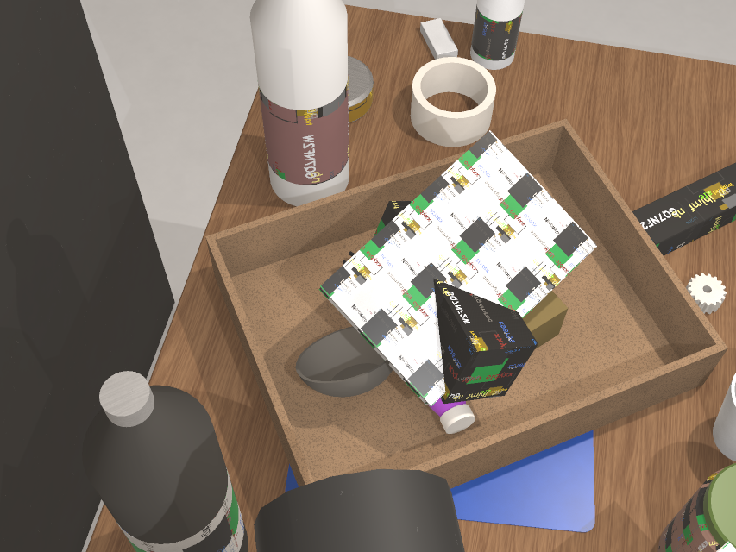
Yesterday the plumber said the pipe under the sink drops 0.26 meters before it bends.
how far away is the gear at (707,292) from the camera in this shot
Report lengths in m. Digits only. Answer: 0.974
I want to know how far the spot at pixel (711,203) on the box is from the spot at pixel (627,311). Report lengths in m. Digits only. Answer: 0.153
